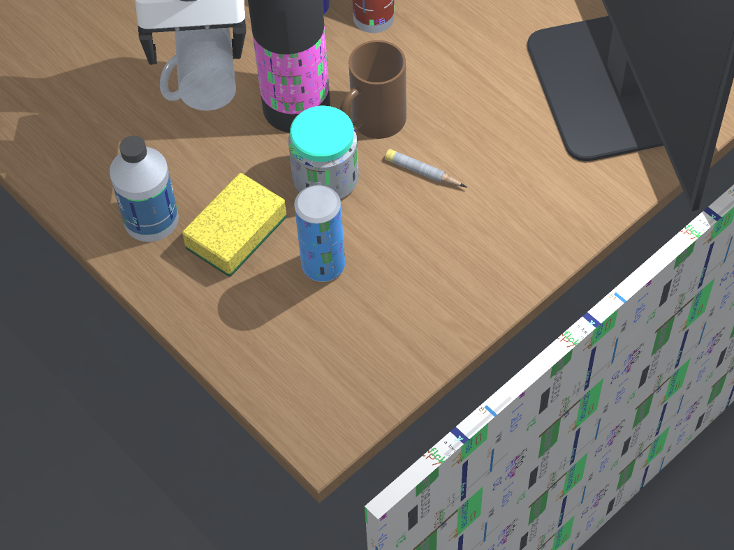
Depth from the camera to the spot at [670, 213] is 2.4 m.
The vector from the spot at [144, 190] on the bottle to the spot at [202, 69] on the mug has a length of 0.15 m.
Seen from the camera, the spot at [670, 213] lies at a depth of 2.4 m.
